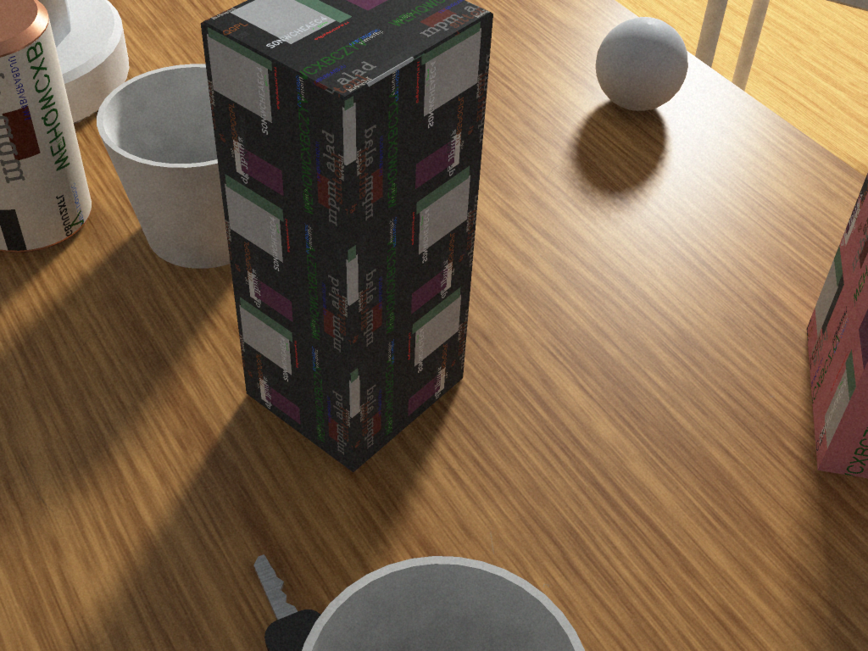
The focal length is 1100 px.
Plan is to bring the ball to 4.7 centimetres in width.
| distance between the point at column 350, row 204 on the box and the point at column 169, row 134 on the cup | 24.7 centimetres |
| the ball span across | 5.5 centimetres |
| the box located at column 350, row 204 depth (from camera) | 38.2 centimetres |
